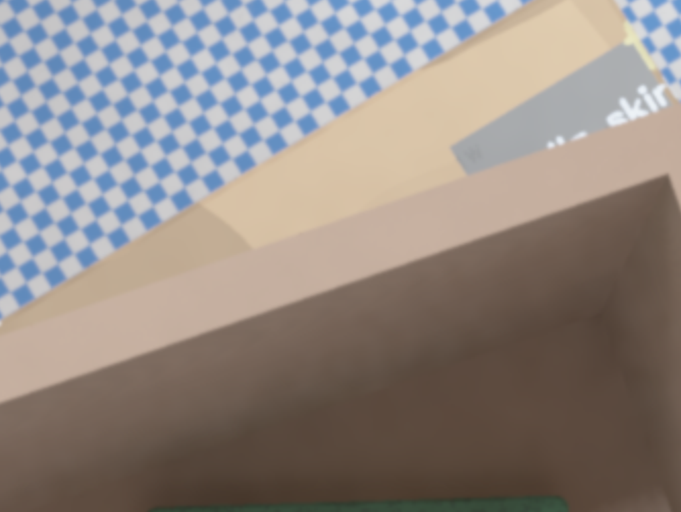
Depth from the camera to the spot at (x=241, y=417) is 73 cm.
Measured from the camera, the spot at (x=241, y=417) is 73 cm away.
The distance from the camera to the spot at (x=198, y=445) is 76 cm.
